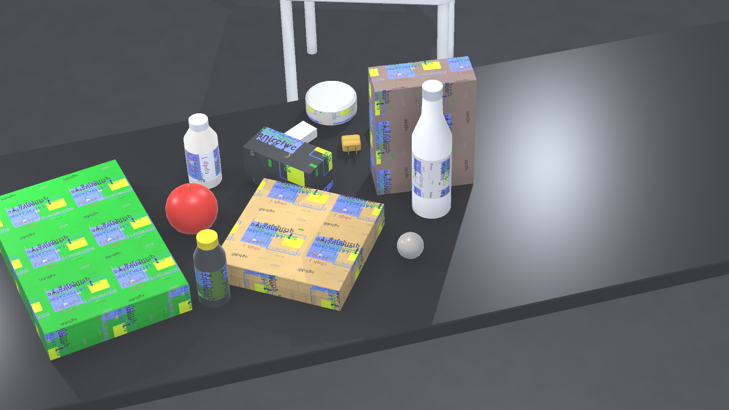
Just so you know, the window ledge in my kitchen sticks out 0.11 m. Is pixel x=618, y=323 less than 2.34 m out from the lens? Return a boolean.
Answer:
False
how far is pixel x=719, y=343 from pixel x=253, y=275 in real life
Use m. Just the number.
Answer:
1.48
